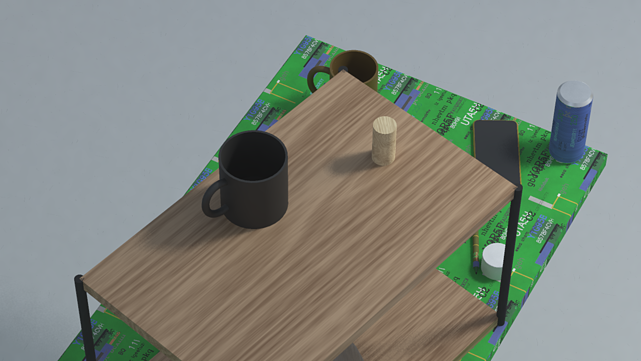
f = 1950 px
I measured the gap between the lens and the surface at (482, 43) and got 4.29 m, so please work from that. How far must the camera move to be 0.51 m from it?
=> 3.78 m
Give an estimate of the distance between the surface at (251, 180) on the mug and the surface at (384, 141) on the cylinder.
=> 0.18 m
